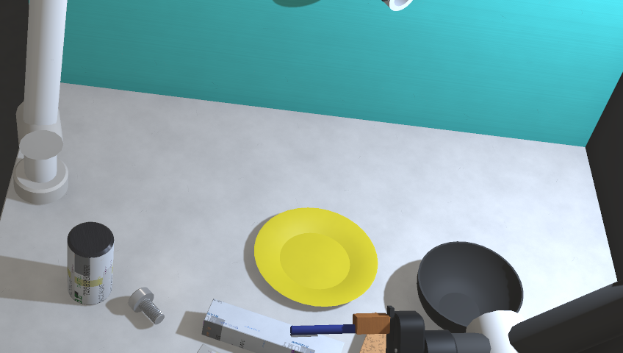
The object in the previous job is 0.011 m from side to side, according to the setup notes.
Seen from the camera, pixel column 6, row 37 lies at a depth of 3.36 m.
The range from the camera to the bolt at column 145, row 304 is 1.57 m.
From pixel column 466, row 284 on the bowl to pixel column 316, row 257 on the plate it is 0.25 m.
